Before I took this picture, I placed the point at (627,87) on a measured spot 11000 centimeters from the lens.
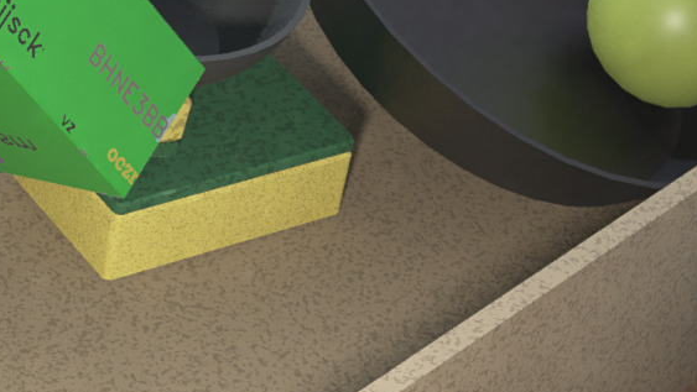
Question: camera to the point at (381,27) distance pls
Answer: 108.9 centimeters.

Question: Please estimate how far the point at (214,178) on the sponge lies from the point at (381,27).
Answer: 8.7 centimeters.

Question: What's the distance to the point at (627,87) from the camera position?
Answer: Roughly 119.5 centimeters. The 11000 centimeters figure must have the wrong number or unit.

